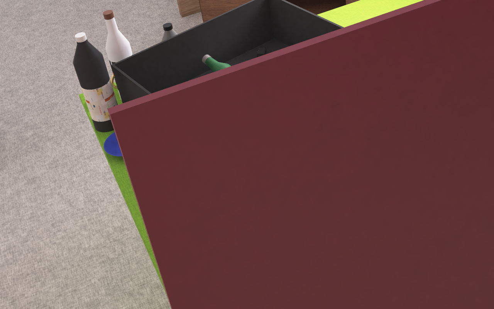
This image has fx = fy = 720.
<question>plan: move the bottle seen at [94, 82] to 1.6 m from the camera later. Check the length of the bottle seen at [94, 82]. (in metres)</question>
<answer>roughly 0.32 m</answer>
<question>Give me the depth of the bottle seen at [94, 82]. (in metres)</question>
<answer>roughly 2.09 m</answer>
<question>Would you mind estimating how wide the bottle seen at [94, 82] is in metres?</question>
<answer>roughly 0.09 m</answer>
